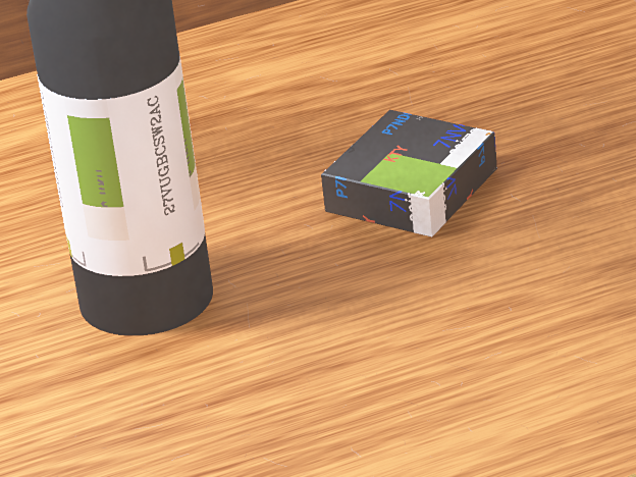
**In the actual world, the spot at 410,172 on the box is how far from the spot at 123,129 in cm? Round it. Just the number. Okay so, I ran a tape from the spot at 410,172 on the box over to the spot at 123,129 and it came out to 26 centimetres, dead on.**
26

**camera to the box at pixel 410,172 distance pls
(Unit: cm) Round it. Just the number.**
182

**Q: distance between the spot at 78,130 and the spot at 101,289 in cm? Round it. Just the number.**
13

